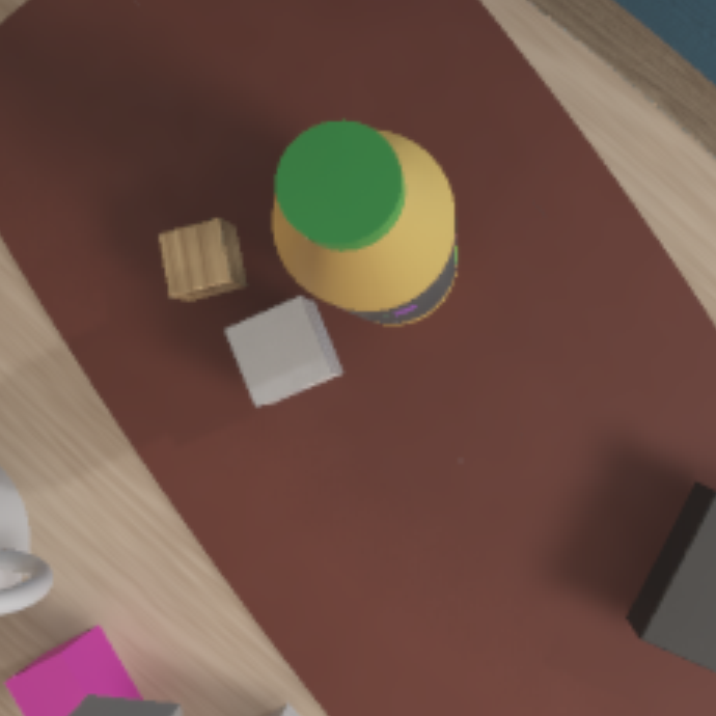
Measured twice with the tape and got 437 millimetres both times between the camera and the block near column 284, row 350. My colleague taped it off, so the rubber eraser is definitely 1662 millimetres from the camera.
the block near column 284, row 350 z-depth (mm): 437
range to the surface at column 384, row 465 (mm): 474
